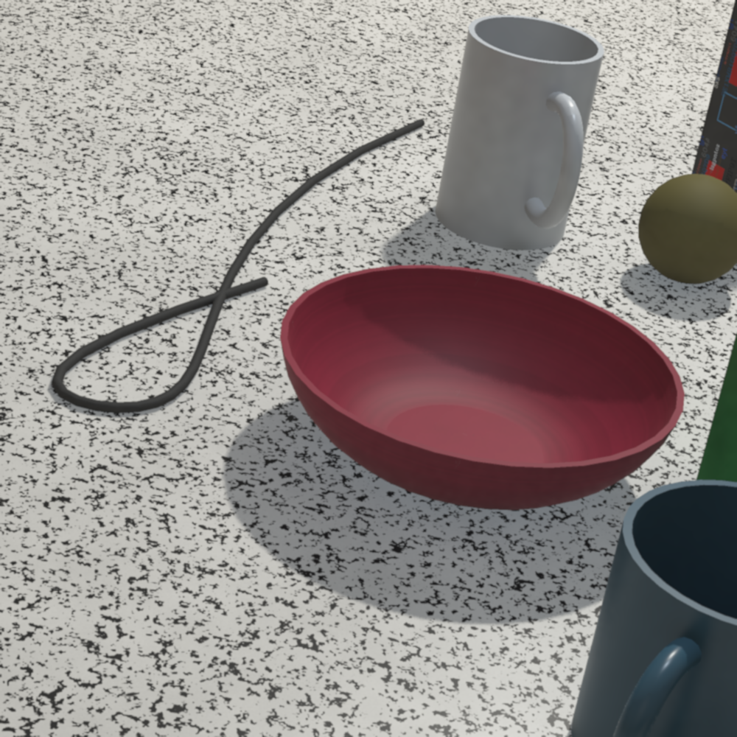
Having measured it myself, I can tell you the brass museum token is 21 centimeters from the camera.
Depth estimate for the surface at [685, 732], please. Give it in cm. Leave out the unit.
59.5
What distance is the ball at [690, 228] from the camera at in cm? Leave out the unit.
95.1
